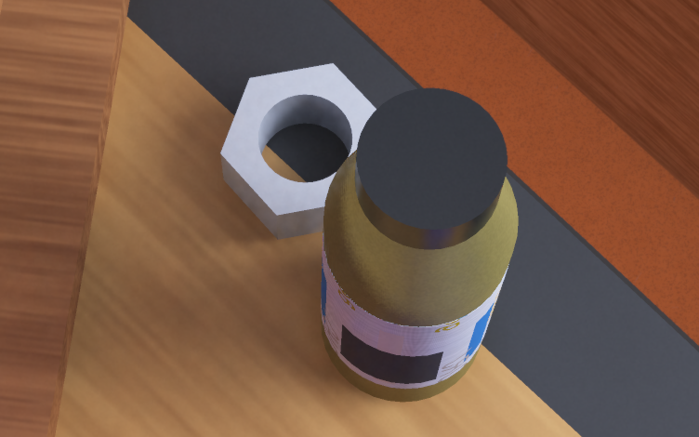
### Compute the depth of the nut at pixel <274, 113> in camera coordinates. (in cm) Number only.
48.6

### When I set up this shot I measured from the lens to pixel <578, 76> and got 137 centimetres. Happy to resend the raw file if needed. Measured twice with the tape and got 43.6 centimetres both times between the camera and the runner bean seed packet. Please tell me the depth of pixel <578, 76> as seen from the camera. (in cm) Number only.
137

